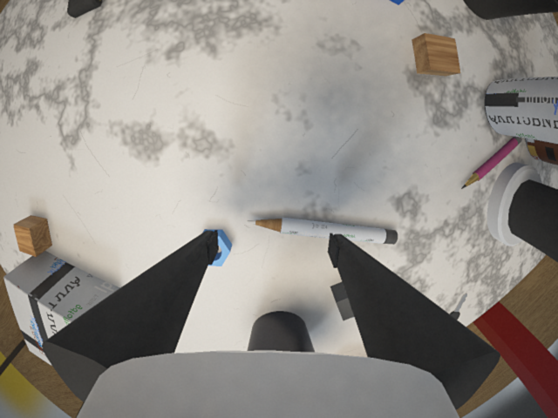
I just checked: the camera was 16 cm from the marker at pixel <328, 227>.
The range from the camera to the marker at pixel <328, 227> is 16 cm.
